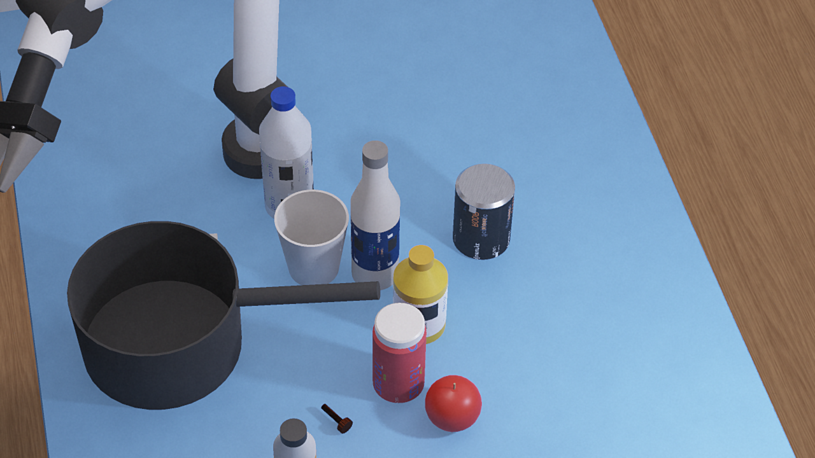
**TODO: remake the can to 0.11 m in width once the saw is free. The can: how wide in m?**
0.07

